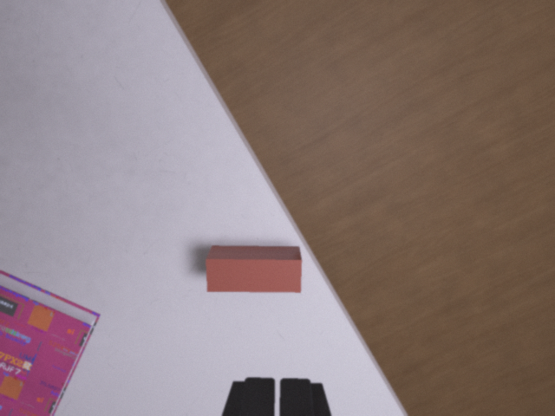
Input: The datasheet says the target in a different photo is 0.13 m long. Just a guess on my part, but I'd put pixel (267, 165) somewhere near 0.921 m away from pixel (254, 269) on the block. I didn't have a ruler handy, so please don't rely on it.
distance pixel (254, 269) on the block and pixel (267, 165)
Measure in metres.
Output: 0.822
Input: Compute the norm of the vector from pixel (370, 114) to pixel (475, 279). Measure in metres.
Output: 0.54
